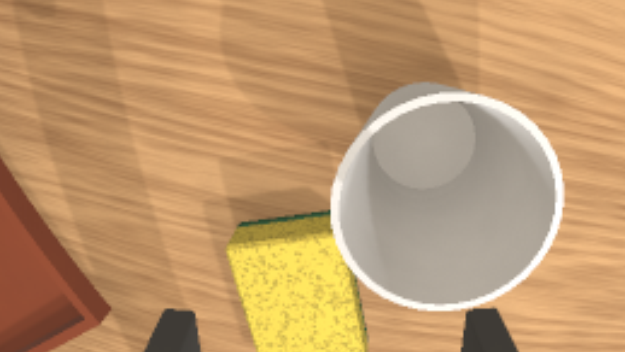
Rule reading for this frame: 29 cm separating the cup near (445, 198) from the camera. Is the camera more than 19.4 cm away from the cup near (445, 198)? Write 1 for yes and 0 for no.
1

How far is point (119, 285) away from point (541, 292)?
I get 28.9 cm.

